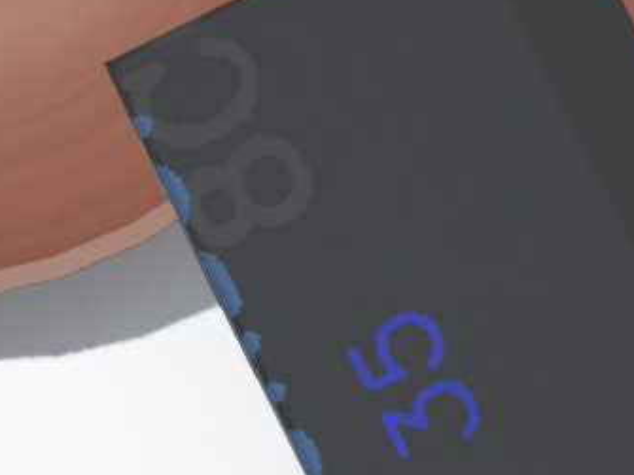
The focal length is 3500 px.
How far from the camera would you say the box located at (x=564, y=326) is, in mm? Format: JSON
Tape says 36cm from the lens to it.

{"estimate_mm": 360}

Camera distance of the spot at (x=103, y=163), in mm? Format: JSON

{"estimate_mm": 511}

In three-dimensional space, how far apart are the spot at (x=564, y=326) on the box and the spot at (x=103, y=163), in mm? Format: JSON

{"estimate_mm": 163}

